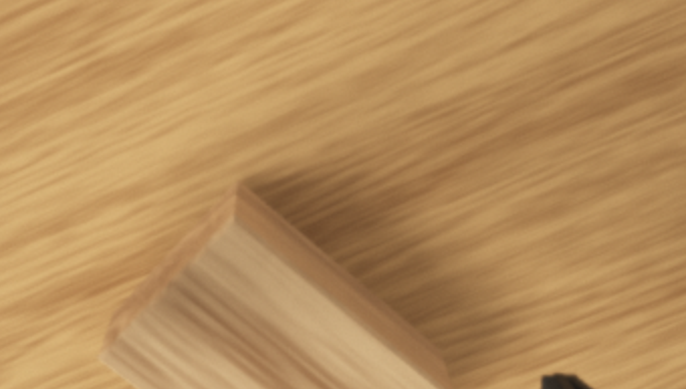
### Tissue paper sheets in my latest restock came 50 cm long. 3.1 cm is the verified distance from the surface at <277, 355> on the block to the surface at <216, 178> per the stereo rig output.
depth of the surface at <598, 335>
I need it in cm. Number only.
17.9

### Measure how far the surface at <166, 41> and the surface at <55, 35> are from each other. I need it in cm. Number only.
1.8

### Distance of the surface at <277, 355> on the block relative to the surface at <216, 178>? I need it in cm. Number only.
3.1

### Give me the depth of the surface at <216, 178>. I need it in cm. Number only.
16.4

